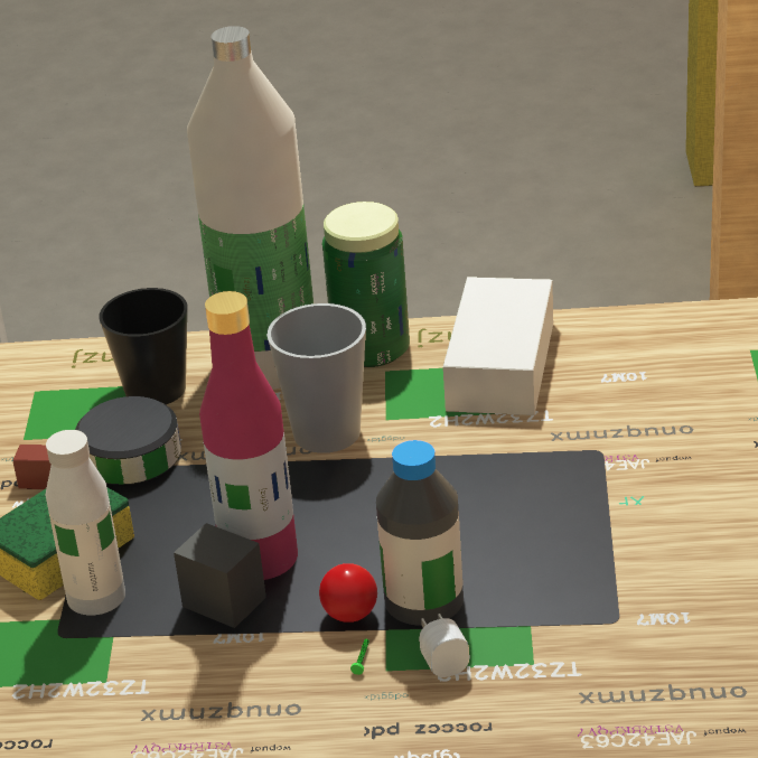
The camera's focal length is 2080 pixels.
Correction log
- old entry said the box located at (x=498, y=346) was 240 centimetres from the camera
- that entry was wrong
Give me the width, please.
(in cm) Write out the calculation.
Distance from the camera ≈ 172.6 cm
Endpoints: (449, 343), (547, 347)
Size in the image = √((547 - 449)² + (347 - 343)²) = 98 px
True size = distance from the camera × size in the image / focal length = 172.6 × 98 / 2080 = 8.1 cm
